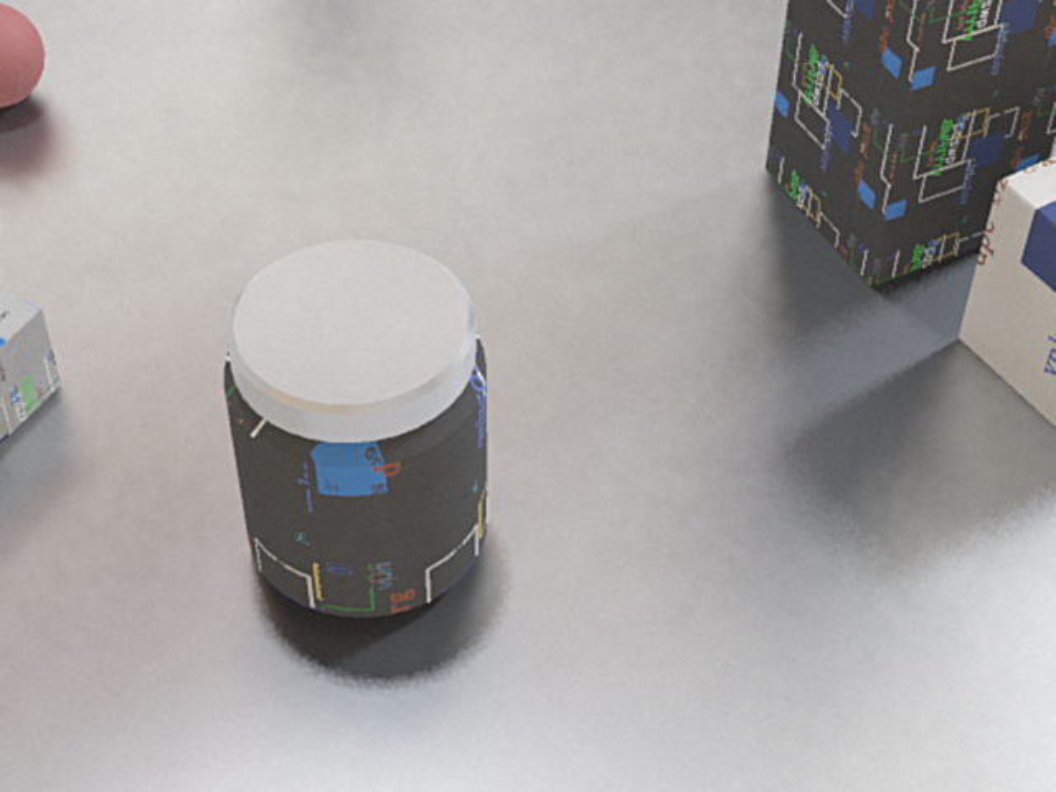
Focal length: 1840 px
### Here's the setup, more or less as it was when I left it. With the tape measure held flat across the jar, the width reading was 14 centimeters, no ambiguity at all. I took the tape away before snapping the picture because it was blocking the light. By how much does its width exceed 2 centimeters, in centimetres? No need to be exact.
12

